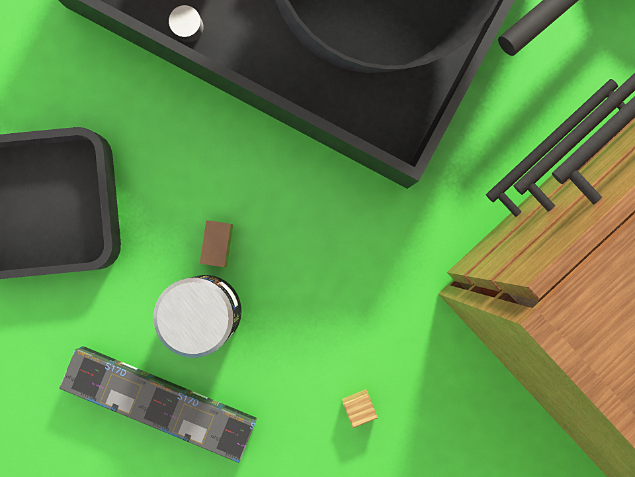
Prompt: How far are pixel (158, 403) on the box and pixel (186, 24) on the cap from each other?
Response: 38 centimetres

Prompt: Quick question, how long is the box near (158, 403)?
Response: 19.3 centimetres

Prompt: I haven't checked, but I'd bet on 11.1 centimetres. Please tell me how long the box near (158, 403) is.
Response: 19.3 centimetres

